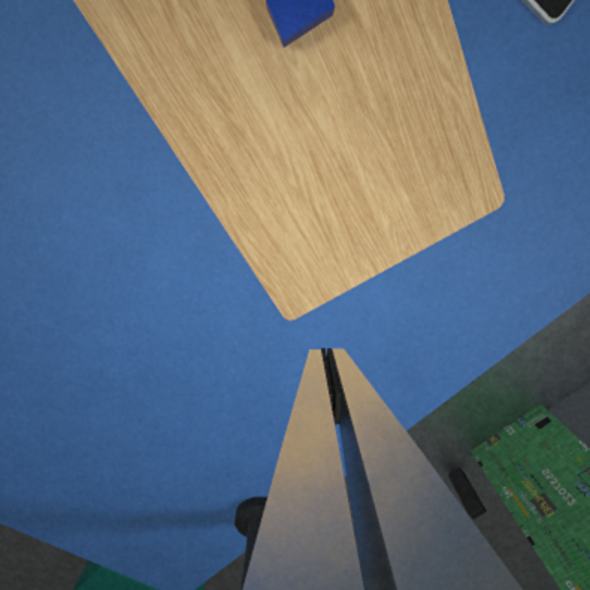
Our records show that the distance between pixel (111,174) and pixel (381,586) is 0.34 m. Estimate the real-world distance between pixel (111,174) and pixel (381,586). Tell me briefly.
0.34 m

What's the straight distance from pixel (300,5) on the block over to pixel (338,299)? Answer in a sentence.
I get 0.23 m.

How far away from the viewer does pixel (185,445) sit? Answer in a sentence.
It's 0.4 m away.

